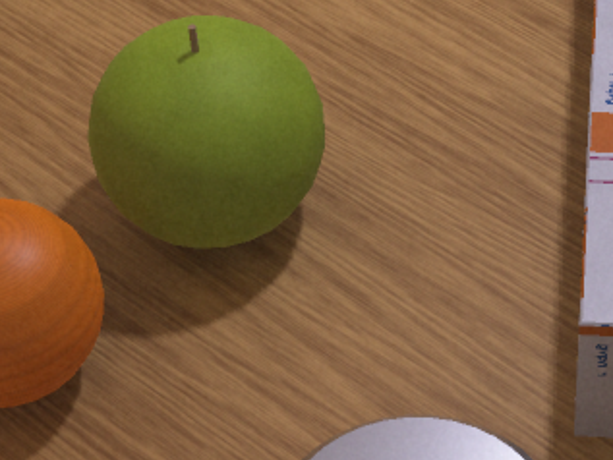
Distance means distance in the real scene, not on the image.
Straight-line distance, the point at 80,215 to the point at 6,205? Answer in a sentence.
A straight line from the point at 80,215 to the point at 6,205 would be 7.6 centimeters long.
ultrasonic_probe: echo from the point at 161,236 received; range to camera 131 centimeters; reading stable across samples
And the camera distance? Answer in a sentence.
Measured from the camera, the point at 161,236 is 131 centimeters away.
